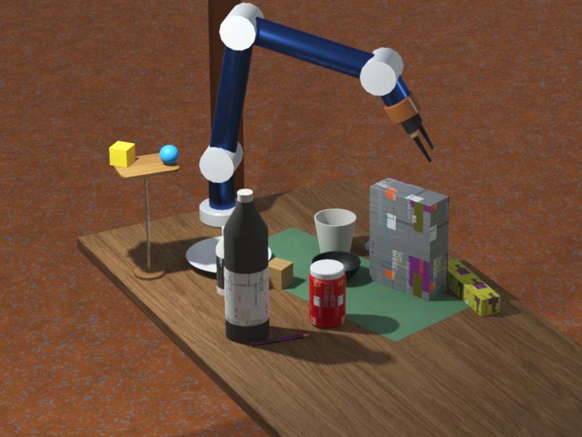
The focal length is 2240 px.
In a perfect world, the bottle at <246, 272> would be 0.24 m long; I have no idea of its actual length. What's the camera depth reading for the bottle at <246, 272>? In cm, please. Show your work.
True size ≈ 31.9 cm
Edges: (245, 189), (247, 343)
Size in the image = sqrt((247 - 245)^2 + (343 - 189)^2) = 154 px
Distance = focal length * true size / size in the image = 2240 * 31.9 / 154 = 464.0 cm
